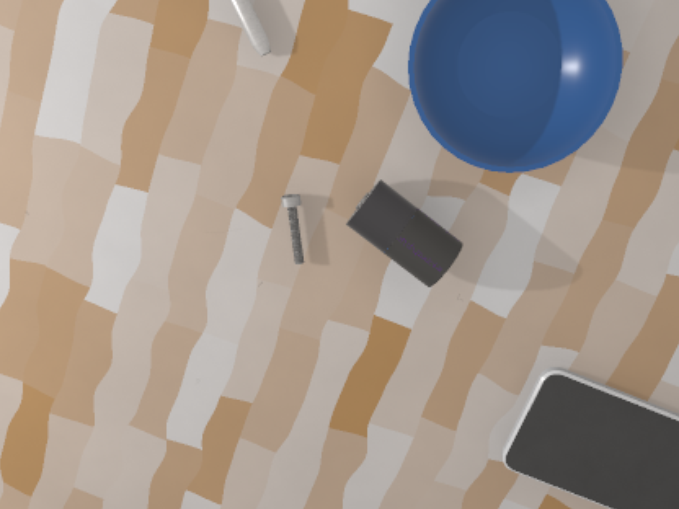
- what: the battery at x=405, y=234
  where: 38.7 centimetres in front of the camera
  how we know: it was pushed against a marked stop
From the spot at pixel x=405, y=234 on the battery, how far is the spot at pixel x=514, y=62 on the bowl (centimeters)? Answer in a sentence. In the real scene, the spot at pixel x=405, y=234 on the battery and the spot at pixel x=514, y=62 on the bowl are separated by 11.3 centimetres, point to point.
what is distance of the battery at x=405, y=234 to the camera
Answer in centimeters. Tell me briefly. The depth of the battery at x=405, y=234 is 38.7 centimetres.
